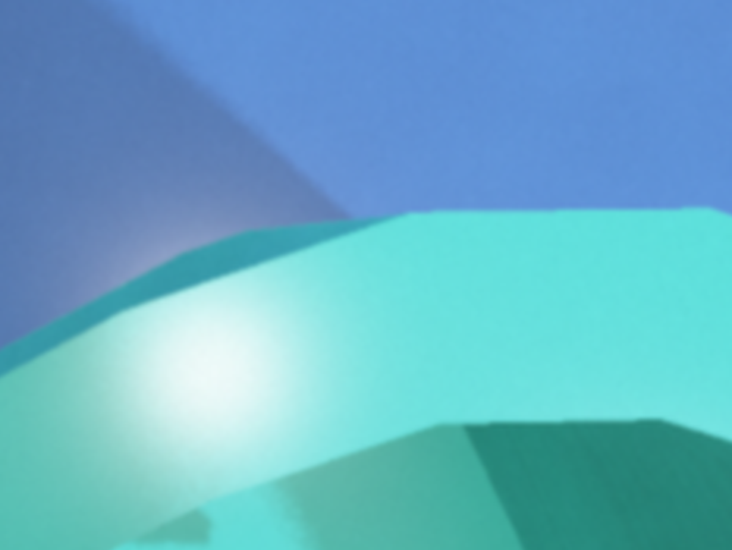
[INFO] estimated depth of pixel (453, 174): 12.2 centimeters
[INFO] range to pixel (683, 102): 12.9 centimeters
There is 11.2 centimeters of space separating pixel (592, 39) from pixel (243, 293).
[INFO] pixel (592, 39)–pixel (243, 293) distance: 11.2 centimeters
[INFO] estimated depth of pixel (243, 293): 2.6 centimeters
